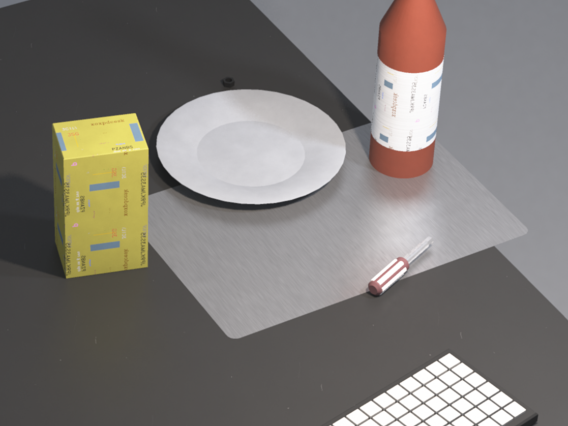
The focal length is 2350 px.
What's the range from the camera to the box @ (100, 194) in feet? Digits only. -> 8.2
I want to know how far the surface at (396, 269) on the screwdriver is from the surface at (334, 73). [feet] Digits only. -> 4.7
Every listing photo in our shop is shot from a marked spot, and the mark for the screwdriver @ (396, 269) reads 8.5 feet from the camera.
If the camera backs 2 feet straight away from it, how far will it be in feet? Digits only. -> 10.5
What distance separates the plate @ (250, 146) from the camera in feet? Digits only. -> 9.1
